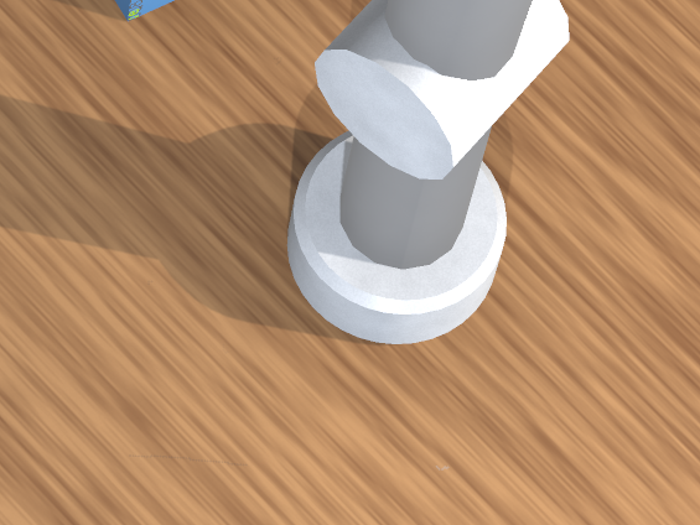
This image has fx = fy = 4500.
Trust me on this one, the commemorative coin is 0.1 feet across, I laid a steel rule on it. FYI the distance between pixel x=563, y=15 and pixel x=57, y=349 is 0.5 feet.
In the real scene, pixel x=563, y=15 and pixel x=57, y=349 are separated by 0.5 feet, point to point.
